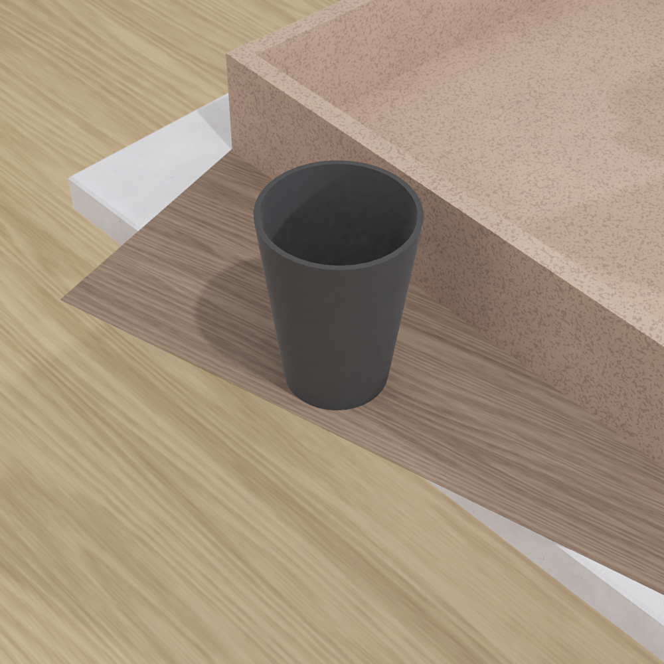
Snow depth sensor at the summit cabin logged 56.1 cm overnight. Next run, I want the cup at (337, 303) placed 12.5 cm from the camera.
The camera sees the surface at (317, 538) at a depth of 136.5 cm.
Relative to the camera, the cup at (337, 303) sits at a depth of 56.2 cm.
